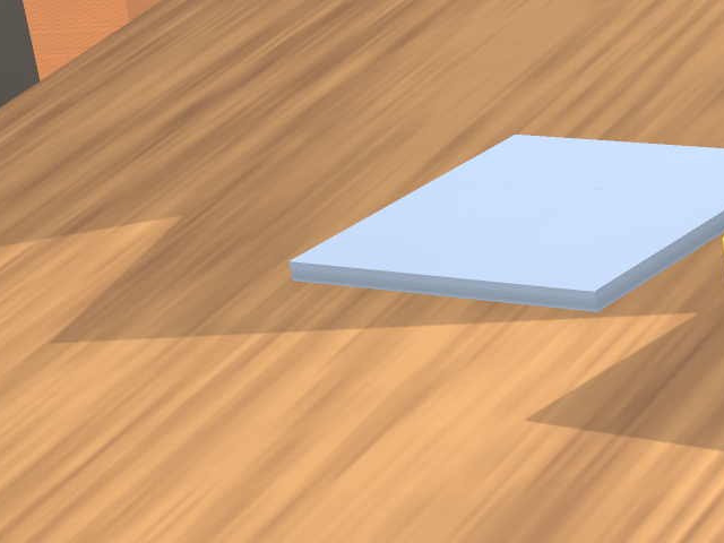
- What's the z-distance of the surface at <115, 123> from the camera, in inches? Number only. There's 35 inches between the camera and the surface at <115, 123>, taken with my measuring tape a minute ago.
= 35
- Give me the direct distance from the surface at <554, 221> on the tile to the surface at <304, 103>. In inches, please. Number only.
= 5.4
